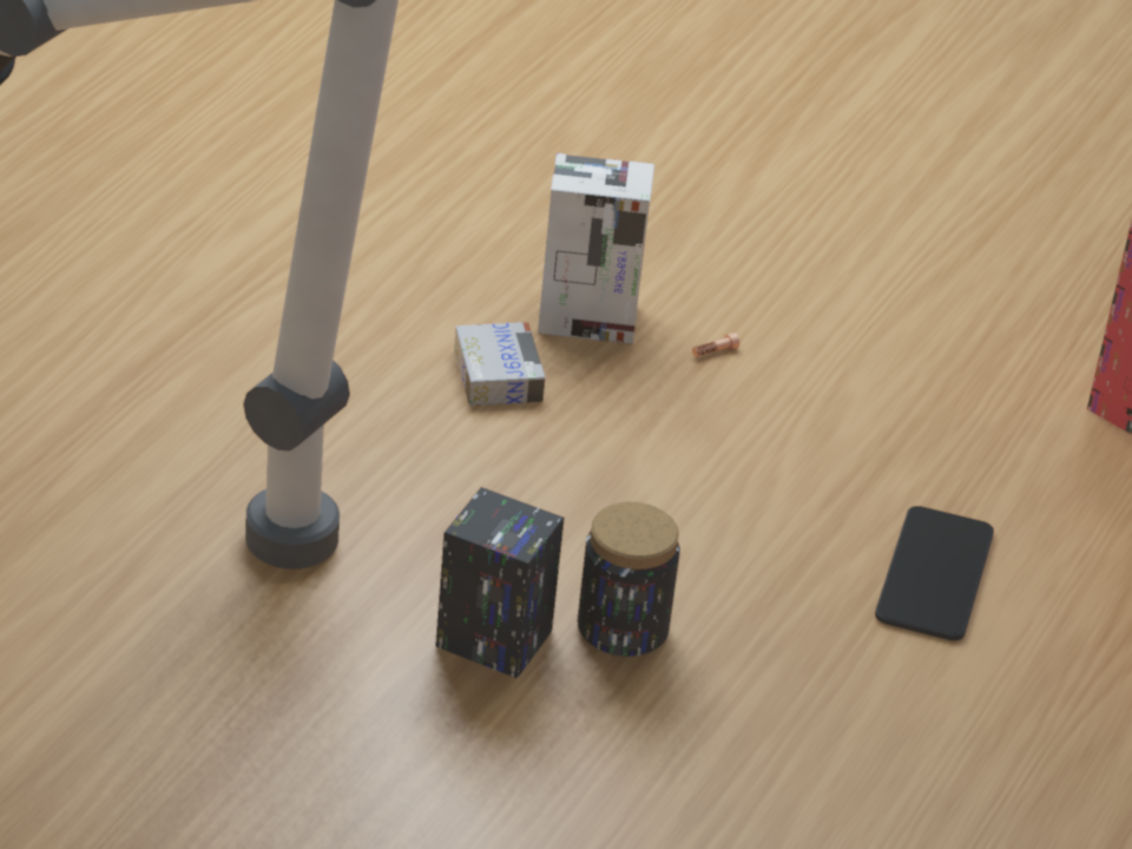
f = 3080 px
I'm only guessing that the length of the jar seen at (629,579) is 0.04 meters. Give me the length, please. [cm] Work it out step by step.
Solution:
Depth: about 252.9 cm
Edge pixels: (619, 654), (638, 502)
Size in the image = sqrt((638 - 619)^2 + (654 - 502)^2) = 153 px
Physical size = depth * size in the image / focal length = 252.9 * 153 / 3080 = 12.6 cm
